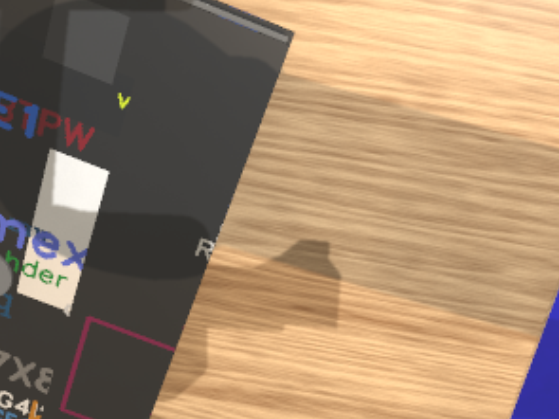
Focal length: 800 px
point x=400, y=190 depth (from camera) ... 276 millimeters.
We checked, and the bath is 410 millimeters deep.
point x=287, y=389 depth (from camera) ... 318 millimeters.
